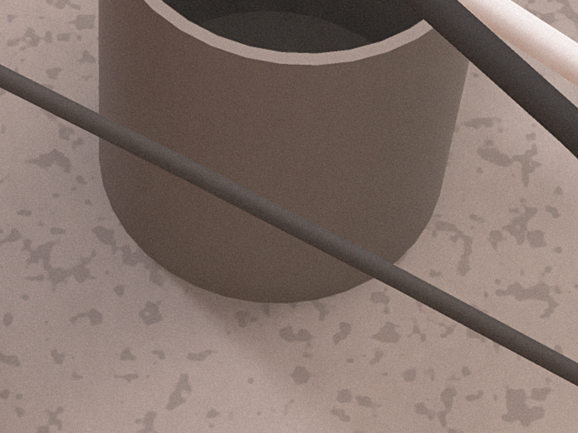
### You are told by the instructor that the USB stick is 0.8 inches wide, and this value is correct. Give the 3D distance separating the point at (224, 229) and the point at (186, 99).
about 2 inches

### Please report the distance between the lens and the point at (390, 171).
about 23.6 inches

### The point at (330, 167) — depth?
about 23 inches

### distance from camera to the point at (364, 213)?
about 24 inches

